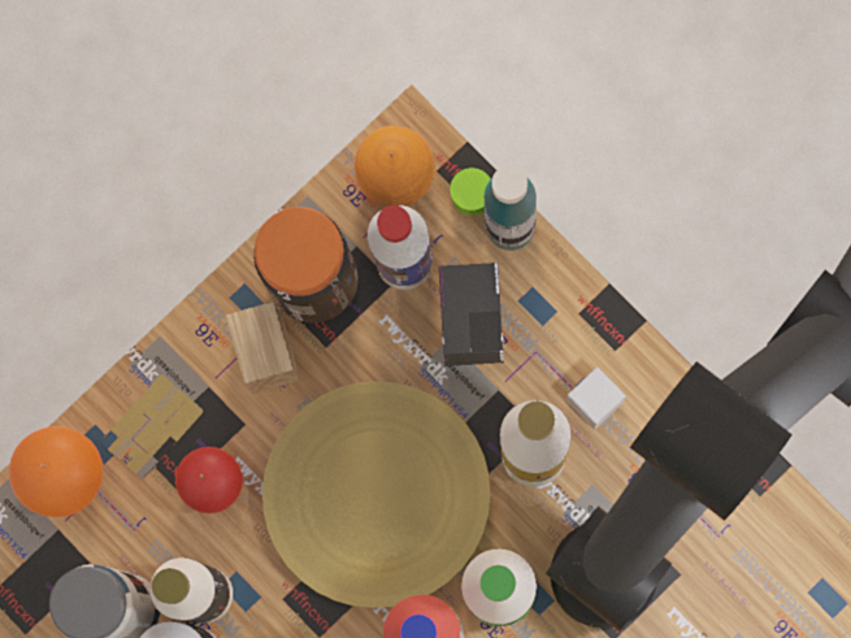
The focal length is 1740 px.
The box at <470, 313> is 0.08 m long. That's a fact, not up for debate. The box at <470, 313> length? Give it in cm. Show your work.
Actual size ≈ 8.0 cm (given)
No estimate is needed, so the answer is 8.0 cm.
